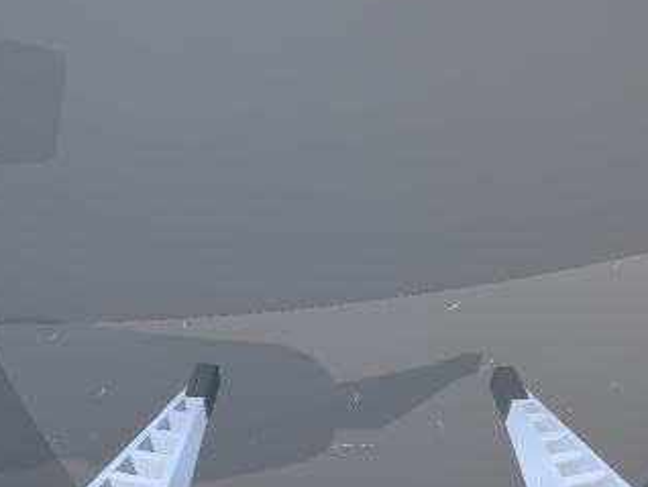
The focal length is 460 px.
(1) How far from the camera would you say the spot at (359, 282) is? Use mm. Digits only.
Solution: 142
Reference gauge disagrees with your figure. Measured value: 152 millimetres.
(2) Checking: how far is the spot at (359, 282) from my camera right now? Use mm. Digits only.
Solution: 152
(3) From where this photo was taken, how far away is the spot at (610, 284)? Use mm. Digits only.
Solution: 150
